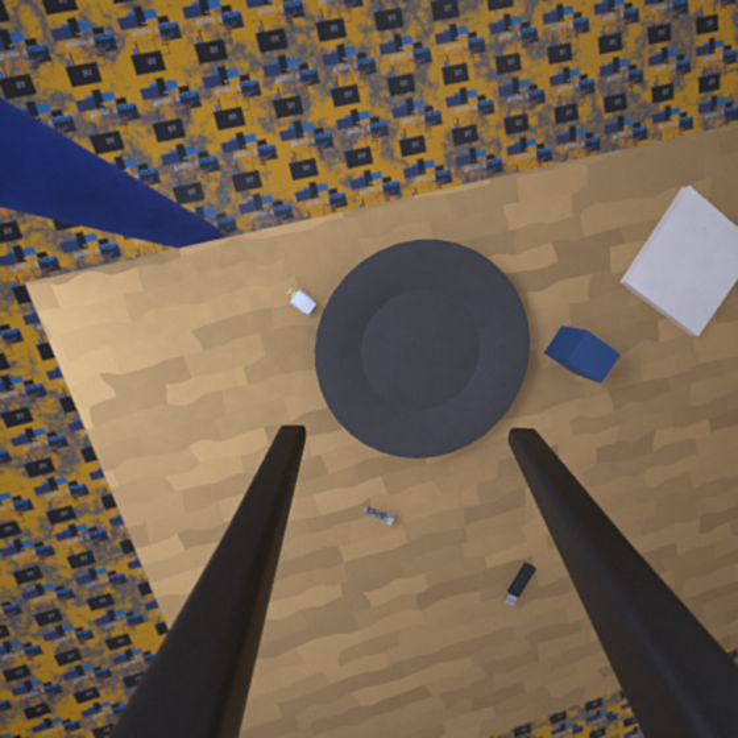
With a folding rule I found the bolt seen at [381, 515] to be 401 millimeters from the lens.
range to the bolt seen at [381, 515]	401 millimeters
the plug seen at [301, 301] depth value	352 millimeters
